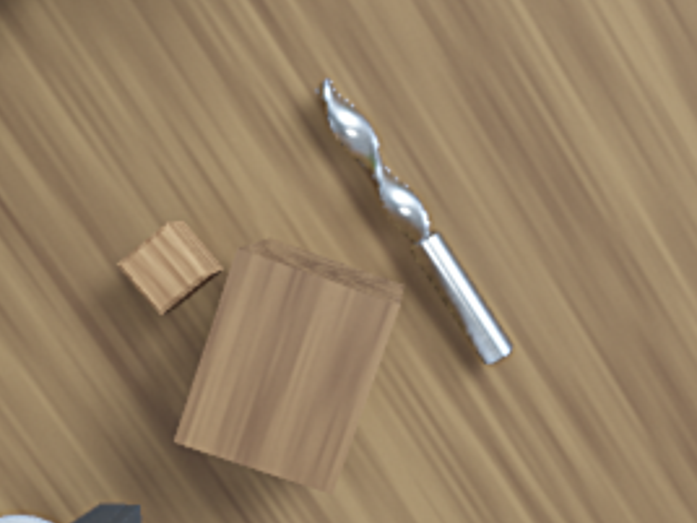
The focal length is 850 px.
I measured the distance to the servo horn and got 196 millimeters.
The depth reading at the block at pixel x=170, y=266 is 252 millimeters.
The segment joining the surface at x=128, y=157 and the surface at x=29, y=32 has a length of 46 millimeters.
